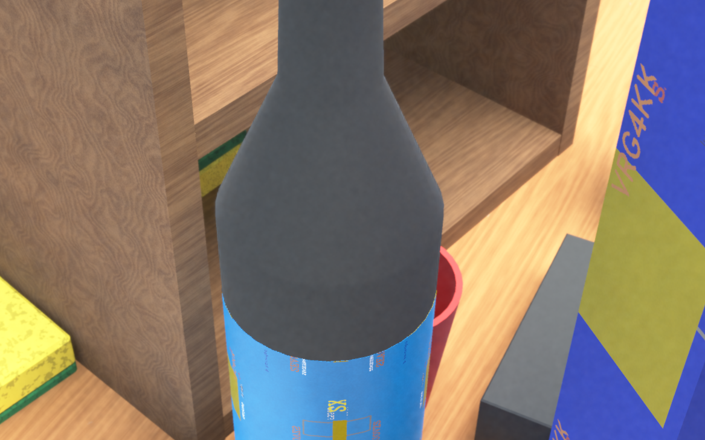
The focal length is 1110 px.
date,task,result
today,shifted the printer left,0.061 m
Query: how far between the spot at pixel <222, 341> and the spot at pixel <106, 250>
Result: Around 0.103 m, point to point.
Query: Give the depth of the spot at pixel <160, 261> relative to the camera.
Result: 0.435 m.
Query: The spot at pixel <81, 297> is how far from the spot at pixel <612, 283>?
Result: About 0.271 m apart.
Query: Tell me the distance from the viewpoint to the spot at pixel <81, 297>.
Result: Roughly 0.51 m.
